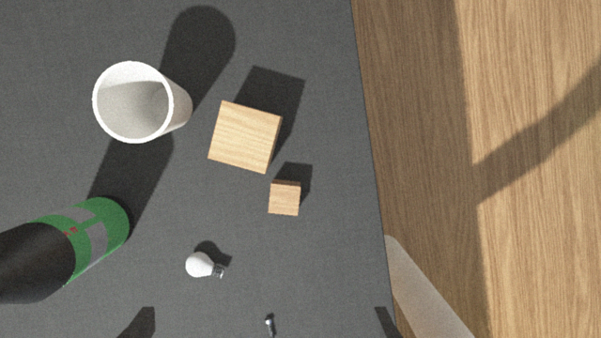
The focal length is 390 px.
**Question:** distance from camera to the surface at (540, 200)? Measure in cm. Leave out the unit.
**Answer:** 119.7

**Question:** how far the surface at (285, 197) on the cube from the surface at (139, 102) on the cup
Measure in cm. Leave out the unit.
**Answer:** 18.7

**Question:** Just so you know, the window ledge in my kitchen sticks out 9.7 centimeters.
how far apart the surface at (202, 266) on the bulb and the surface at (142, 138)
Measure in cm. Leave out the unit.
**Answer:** 17

